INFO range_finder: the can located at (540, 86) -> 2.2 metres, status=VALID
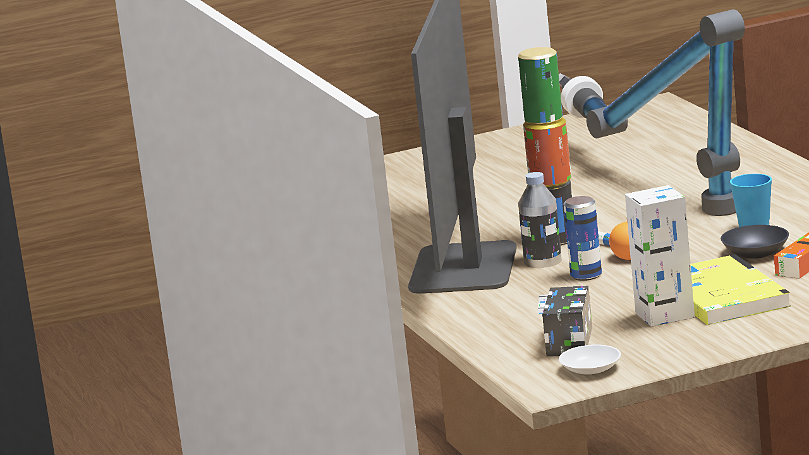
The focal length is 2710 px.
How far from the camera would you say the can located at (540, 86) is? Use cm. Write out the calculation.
Depth = 220.0 cm (your figure)
No estimate is needed, so the answer is 220.0 cm.
